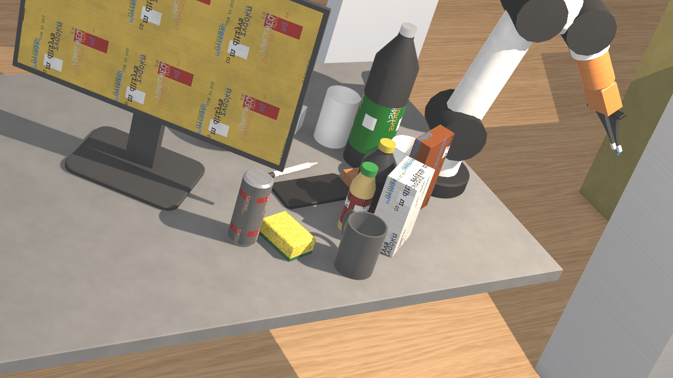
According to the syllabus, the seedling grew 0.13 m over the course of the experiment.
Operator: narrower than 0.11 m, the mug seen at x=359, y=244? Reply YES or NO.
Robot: YES
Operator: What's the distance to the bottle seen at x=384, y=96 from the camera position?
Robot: 2.24 m
